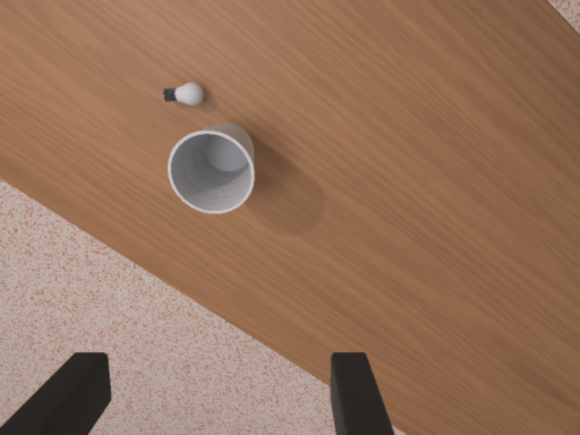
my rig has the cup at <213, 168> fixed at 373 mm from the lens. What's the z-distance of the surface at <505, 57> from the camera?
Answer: 330 mm
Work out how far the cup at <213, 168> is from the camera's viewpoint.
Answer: 373 mm
